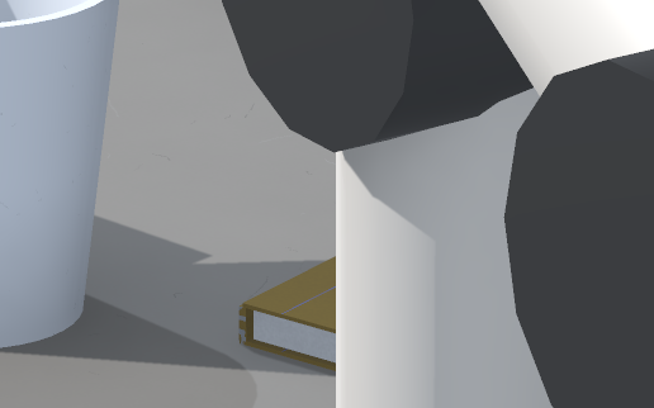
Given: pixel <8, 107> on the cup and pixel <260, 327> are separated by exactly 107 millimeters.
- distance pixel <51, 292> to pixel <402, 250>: 403 millimeters
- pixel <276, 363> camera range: 1677 millimeters
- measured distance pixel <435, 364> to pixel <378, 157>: 52 millimeters
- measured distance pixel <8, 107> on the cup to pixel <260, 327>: 107 millimeters
